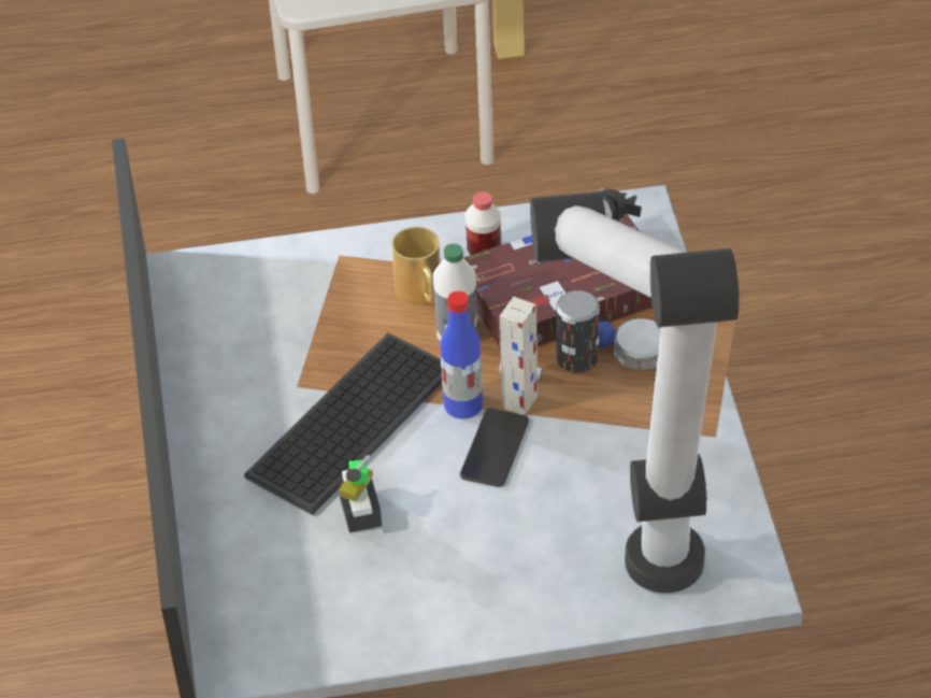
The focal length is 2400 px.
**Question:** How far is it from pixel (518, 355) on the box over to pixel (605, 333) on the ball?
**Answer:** 0.21 m

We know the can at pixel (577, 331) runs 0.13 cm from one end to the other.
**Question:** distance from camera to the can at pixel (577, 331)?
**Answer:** 3.67 m

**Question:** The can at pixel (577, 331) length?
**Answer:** About 0.13 m, going by the photo. Is 0.13 cm a typo?

